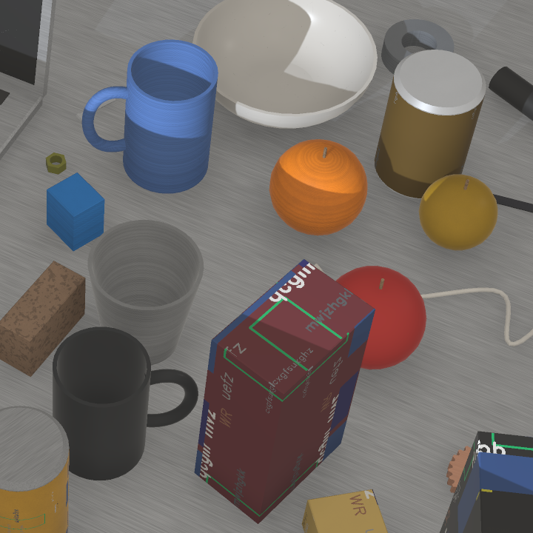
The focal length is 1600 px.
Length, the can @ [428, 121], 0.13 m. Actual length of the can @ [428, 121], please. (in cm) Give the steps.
Physical span = 13.0 cm, as given
Answer: 13.0 cm
